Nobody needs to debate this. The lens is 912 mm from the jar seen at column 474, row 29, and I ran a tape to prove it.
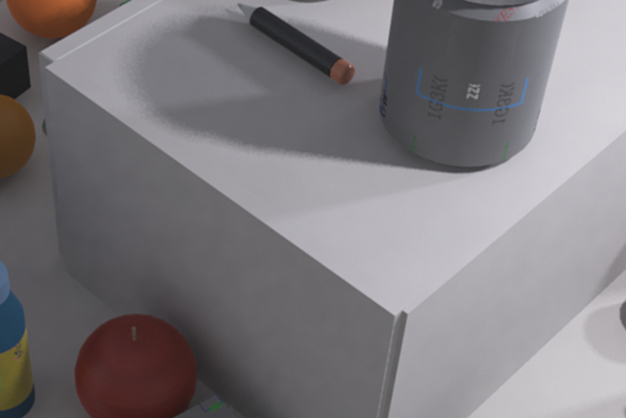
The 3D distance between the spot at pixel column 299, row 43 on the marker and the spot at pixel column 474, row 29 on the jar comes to 207 mm.
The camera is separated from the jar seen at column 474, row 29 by 912 mm.
